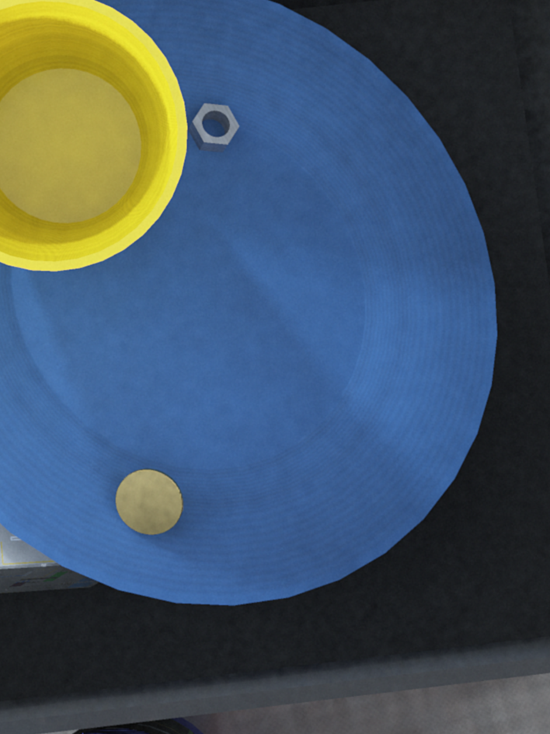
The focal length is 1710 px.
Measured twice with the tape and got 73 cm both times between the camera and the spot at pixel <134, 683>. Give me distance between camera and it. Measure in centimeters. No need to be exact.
73

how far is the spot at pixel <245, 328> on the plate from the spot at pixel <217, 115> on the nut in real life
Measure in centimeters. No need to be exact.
9

